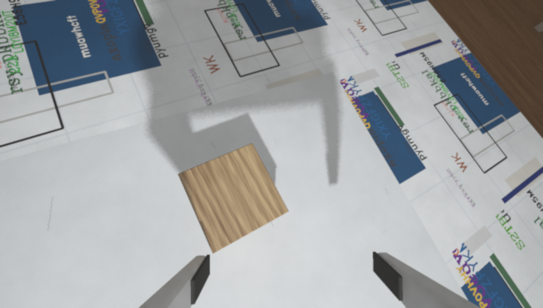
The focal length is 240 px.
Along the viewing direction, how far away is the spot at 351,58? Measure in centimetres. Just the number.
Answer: 27.8
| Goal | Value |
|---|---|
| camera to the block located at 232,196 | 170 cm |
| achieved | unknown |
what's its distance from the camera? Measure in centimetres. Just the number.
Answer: 14.6
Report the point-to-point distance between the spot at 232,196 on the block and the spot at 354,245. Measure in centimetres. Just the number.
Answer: 11.9
